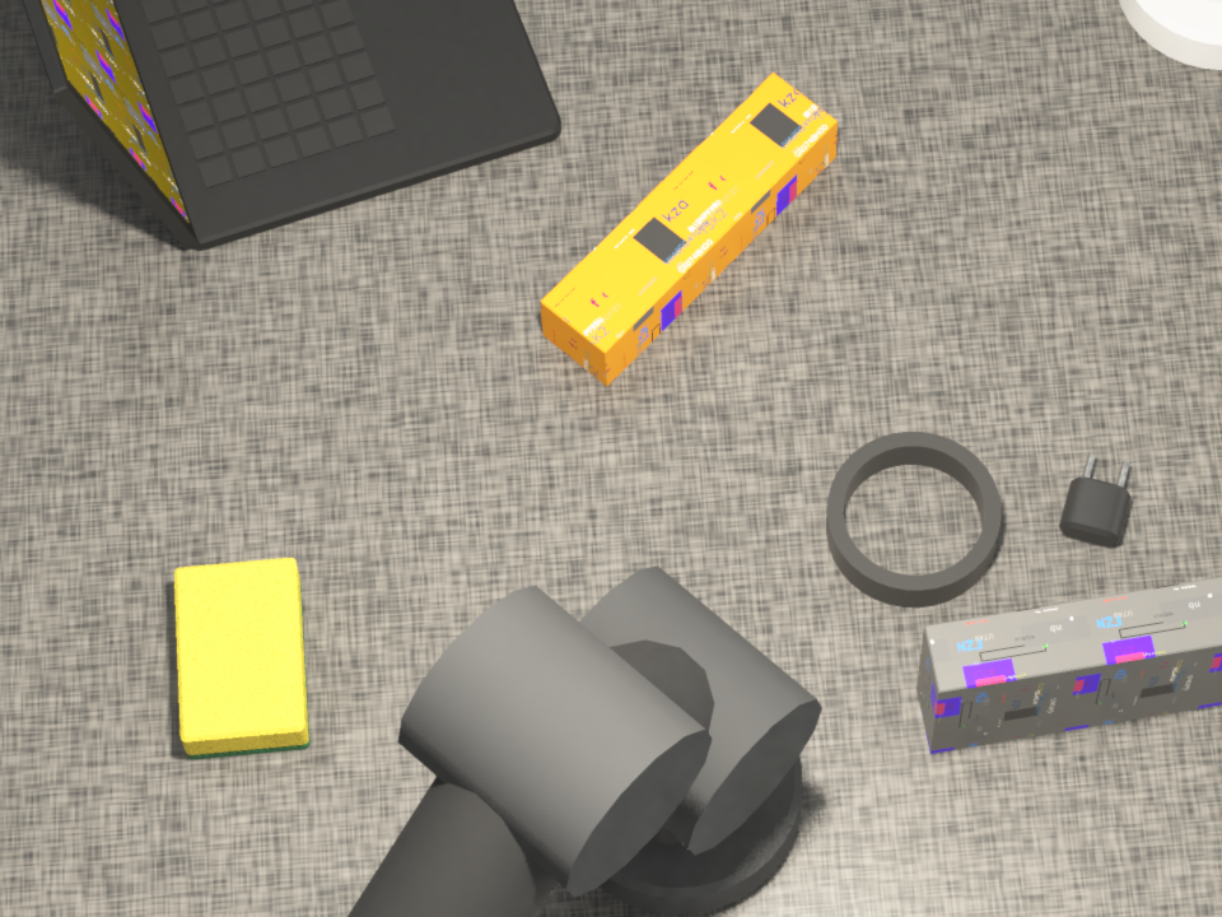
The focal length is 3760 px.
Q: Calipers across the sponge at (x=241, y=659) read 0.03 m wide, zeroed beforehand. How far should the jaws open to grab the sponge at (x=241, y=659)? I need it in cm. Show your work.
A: Physical size ≈ 3.0 cm (as stated)
So the width is 3.0 cm.
